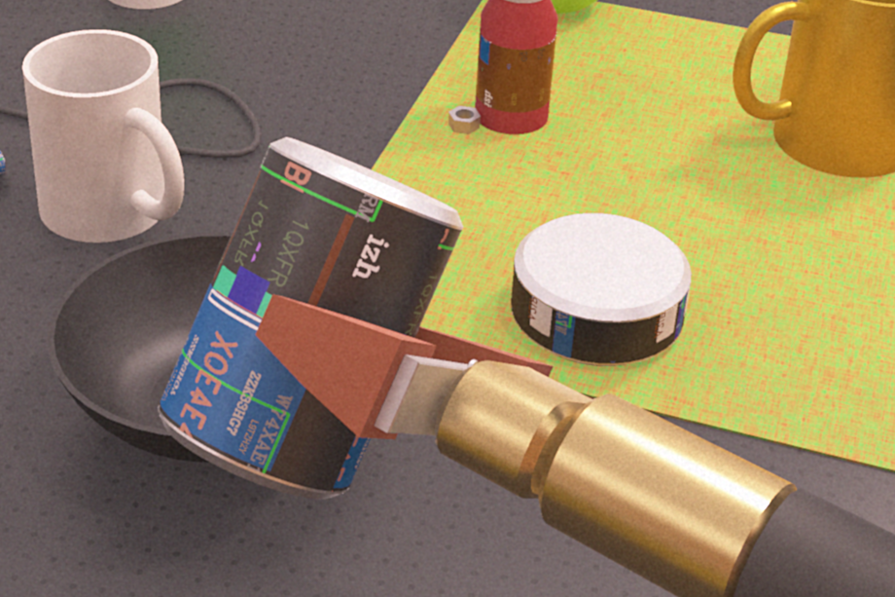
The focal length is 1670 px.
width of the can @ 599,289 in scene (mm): 82
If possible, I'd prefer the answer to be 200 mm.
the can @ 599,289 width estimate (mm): 82
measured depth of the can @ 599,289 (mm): 790
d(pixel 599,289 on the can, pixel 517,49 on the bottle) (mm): 194
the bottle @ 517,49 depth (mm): 934
